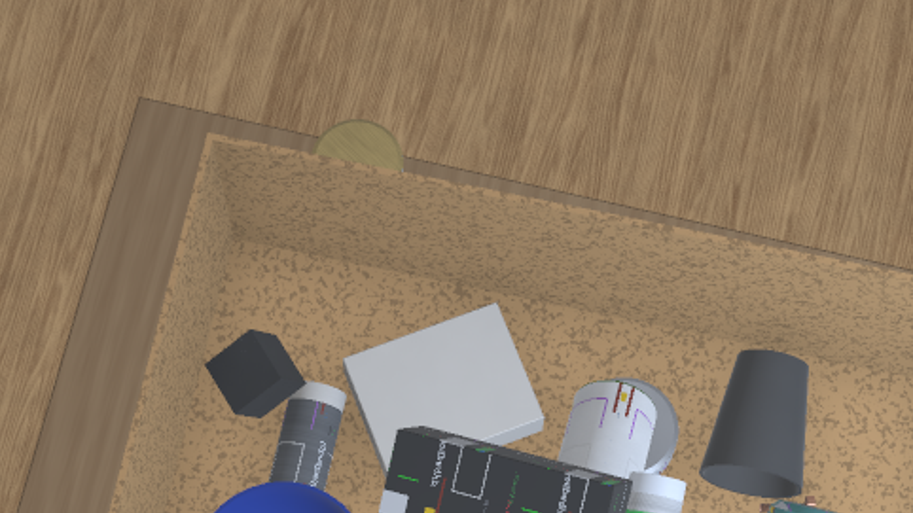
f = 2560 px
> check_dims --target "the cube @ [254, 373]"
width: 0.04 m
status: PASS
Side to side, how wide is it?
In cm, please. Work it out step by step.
Real span ≈ 4.0 cm, as given
So the width is 4.0 cm.
